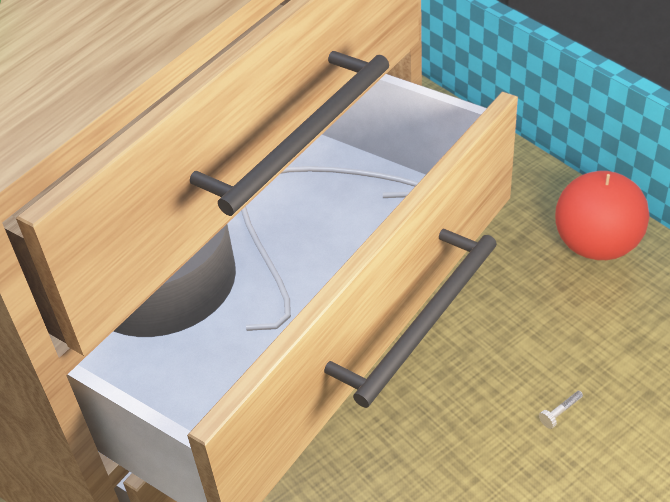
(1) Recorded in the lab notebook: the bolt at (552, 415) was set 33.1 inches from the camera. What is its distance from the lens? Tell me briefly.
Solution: 33.1 inches from the camera.
